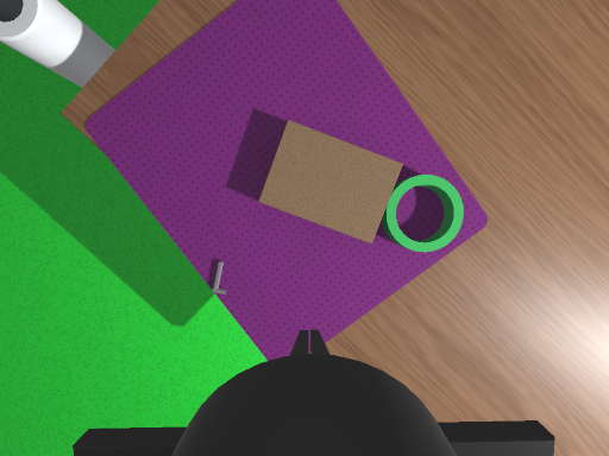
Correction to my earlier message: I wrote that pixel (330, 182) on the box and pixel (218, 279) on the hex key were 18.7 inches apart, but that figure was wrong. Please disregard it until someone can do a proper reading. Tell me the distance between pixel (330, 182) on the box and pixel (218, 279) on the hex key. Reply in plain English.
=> My estimate is 7.9 inches.
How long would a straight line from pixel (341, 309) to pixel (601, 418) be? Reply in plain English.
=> Roughly 16.5 inches.
